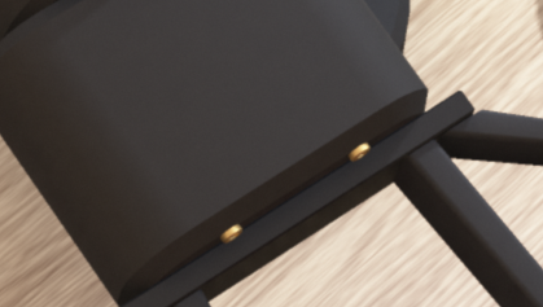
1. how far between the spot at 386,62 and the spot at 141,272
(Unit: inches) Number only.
2.8
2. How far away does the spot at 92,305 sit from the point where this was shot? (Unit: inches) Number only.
35.8
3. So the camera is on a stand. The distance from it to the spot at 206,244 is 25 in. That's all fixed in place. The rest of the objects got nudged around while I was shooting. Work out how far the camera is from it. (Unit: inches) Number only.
25
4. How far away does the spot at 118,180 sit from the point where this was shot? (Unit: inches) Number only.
25
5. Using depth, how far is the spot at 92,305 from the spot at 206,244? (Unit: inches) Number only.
13.9
